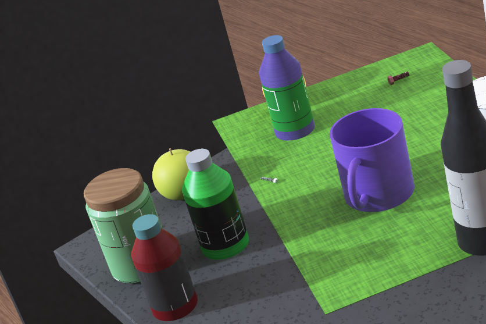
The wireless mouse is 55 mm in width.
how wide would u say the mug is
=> 89 mm
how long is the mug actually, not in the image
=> 133 mm
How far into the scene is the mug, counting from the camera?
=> 1239 mm
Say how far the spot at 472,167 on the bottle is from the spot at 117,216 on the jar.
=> 419 mm
